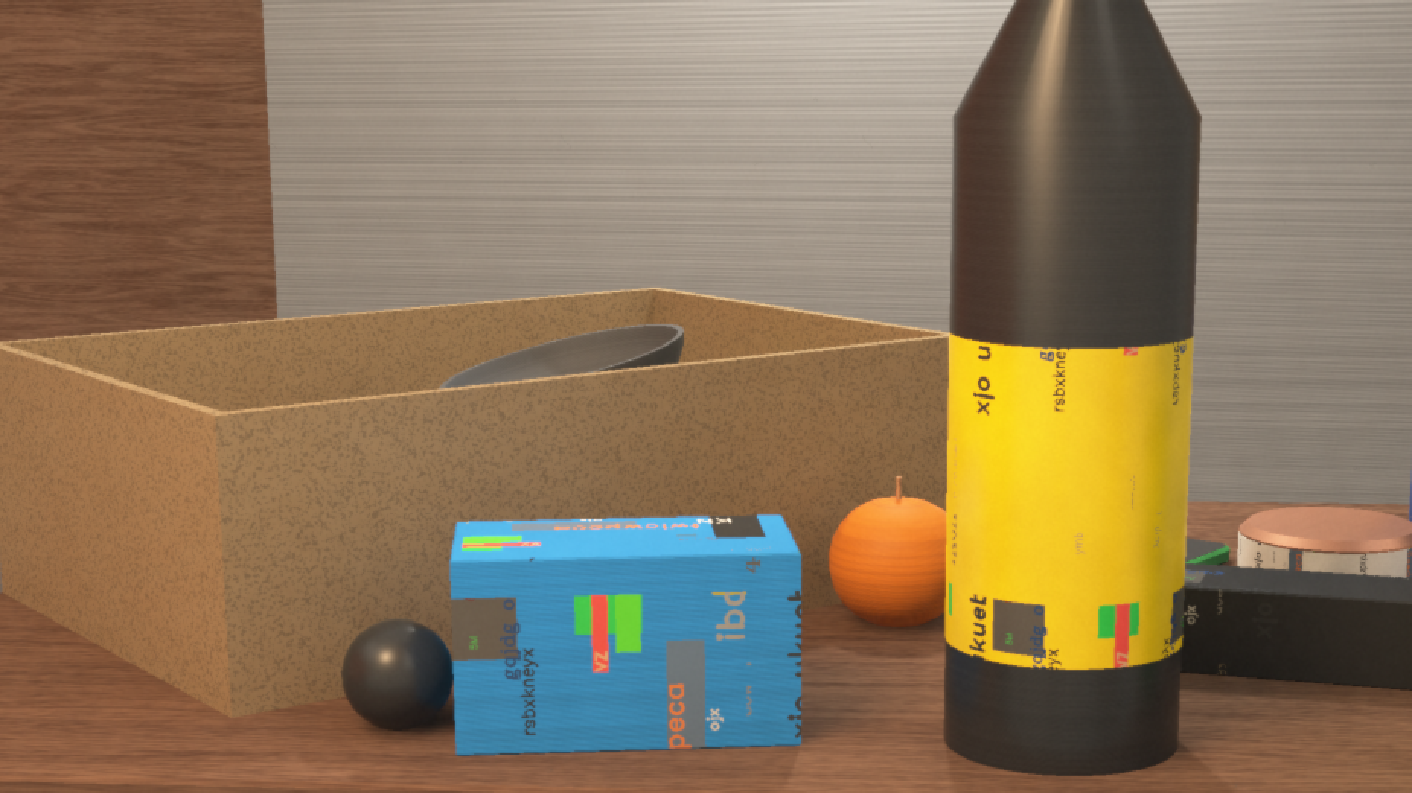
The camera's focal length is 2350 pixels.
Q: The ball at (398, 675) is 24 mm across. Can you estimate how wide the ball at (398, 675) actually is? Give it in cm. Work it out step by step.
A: Real span ~ 2.4 cm (as stated)
So the width is 2.4 cm.
